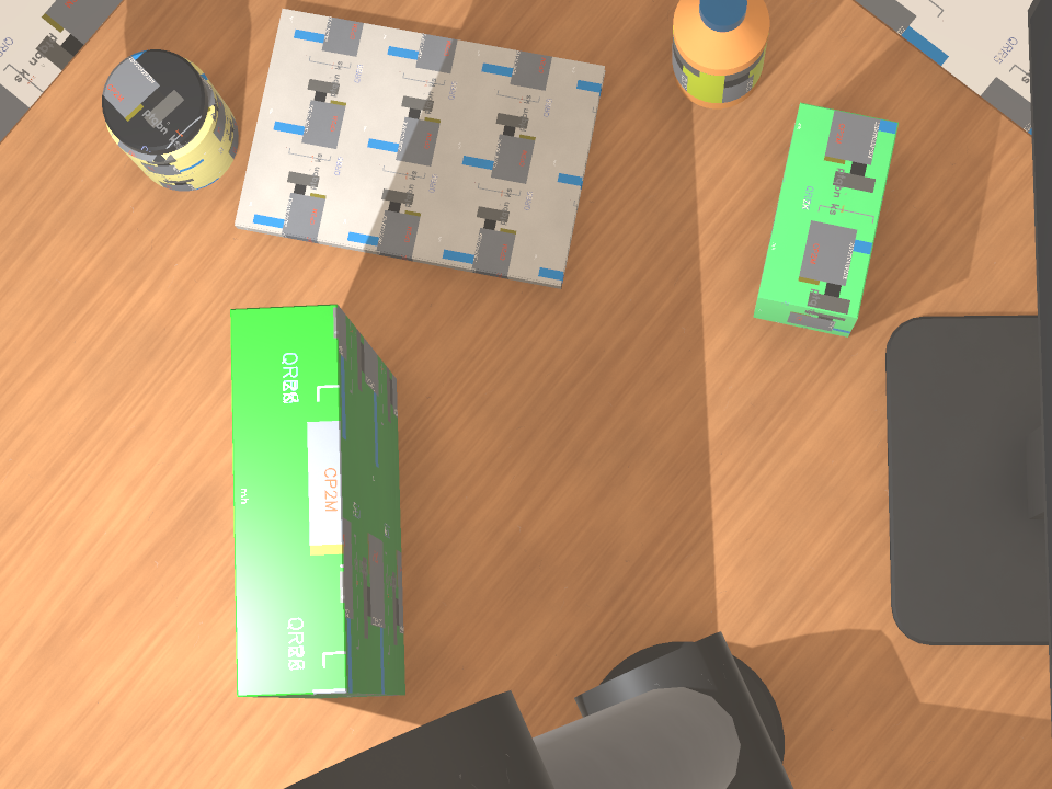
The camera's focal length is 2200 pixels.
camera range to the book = 1.51 meters
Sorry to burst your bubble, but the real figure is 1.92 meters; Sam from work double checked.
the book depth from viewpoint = 1.92 meters
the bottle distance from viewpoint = 1.79 meters
